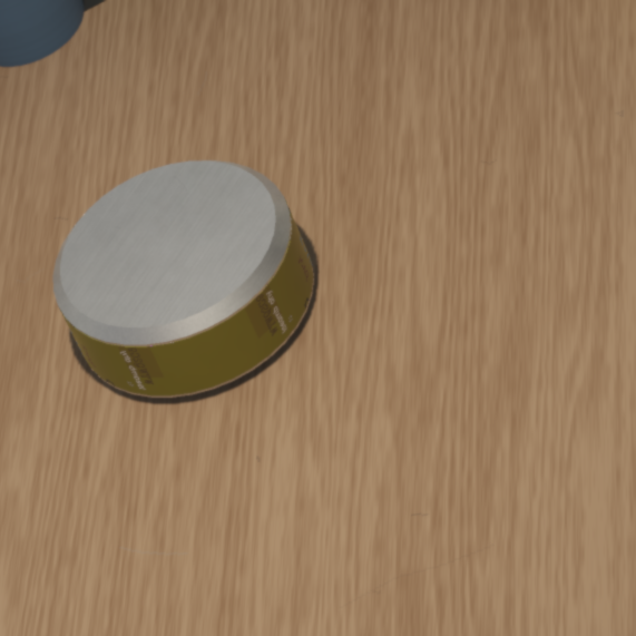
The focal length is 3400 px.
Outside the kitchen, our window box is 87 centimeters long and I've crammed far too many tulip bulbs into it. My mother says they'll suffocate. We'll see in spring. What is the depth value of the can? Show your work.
True size: about 8.3 cm
Edges: (69, 327), (298, 229)
Size in the image = sqrt((298 - 69)^2 + (327 - 229)^2) = 249 px
Distance from the camera = focal length * true size / size in the image = 3400 * 8.3 / 249 = 113.3 cm
